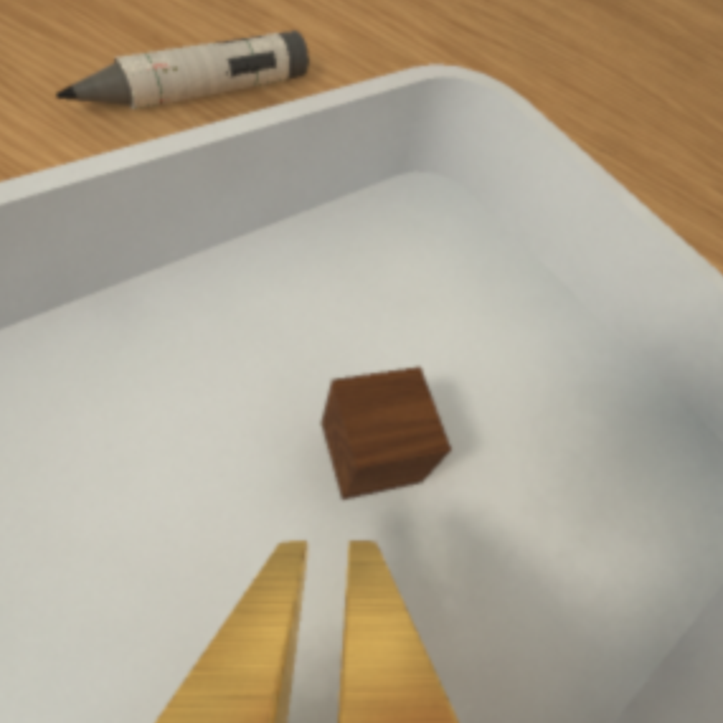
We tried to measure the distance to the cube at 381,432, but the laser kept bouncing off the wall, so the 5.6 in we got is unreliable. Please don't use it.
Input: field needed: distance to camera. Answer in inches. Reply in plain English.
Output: It's about 5.3 in away.
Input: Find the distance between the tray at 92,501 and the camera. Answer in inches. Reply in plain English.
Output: 5.4 in or so.
